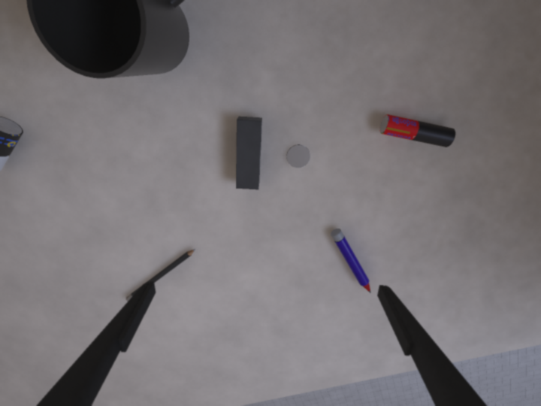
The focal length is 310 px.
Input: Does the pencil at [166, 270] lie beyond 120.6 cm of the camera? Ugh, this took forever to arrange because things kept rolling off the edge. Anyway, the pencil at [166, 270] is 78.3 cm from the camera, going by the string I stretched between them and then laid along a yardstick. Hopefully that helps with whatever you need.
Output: no
